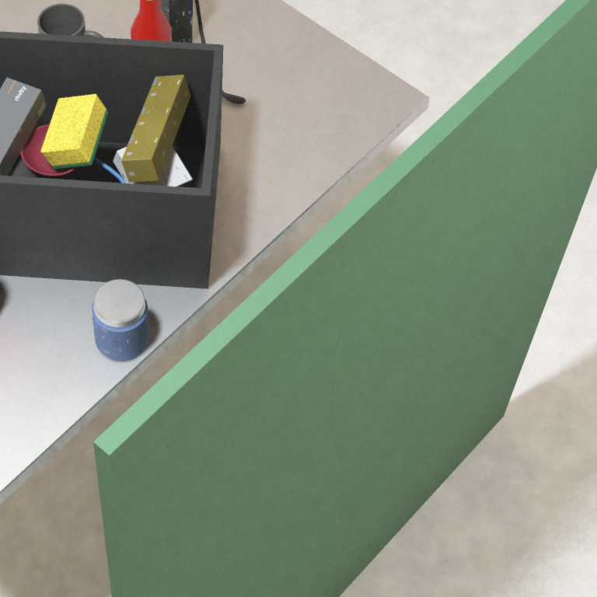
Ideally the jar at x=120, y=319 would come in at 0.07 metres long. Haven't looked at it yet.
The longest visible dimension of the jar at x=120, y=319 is 0.11 metres.
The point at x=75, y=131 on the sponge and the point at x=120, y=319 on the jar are 0.26 metres apart.
